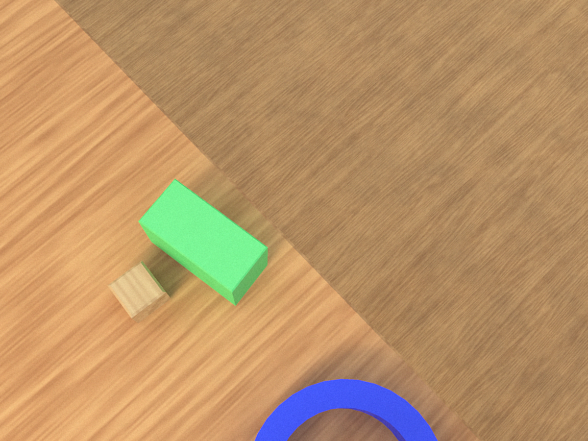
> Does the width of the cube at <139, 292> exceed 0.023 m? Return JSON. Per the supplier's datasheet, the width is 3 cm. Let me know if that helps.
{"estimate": true}
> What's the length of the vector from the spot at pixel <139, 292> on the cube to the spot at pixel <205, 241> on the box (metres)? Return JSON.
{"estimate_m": 0.064}
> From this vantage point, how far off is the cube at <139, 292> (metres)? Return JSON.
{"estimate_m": 0.487}
